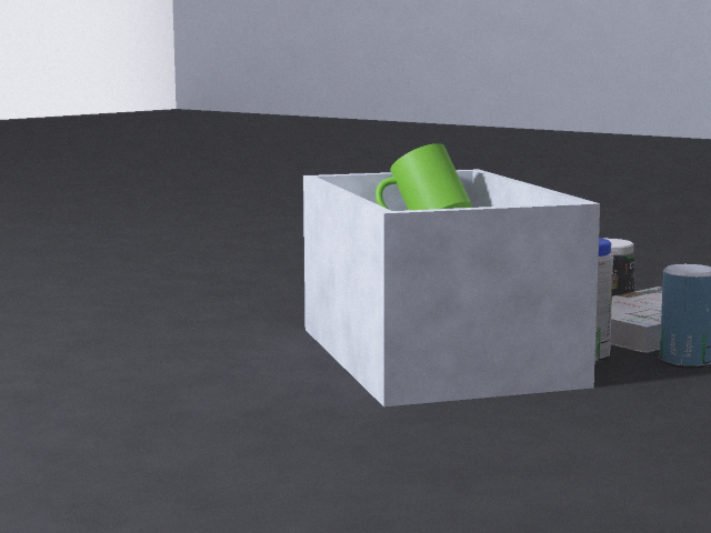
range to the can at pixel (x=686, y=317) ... 1507 mm
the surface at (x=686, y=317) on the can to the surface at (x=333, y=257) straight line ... 446 mm
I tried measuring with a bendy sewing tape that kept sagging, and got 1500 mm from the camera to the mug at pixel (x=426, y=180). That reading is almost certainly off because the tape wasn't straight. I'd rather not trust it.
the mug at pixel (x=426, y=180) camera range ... 1627 mm
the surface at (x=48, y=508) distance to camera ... 1080 mm
